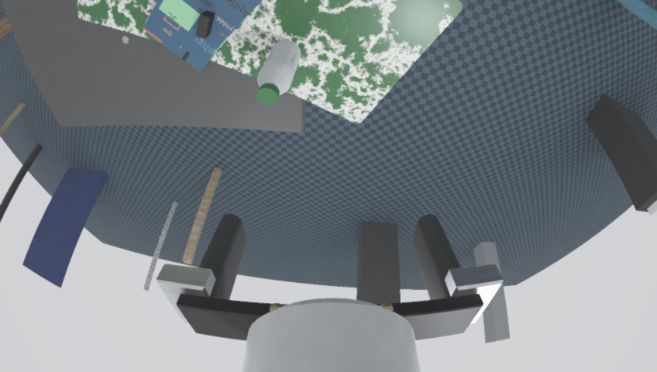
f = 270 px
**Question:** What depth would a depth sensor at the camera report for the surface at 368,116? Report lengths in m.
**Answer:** Approx. 1.56 m.

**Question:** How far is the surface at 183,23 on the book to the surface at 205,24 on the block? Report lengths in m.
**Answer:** Approx. 0.06 m.

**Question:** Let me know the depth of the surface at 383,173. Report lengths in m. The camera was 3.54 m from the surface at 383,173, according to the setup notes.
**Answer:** 3.54 m.

